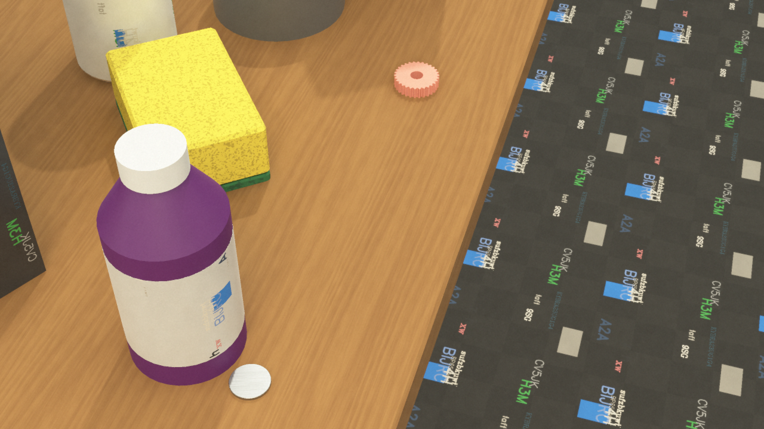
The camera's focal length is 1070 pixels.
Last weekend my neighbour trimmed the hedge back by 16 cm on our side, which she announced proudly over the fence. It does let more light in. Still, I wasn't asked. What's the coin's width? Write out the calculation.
Depth ≈ 51.8 cm
Endpoints: (228, 382), (271, 382)
Size in pixels = 271 - 228 = 43 px
Actual size = depth * size in pixels / focal length = 51.8 * 43 / 1070 = 2.1 cm
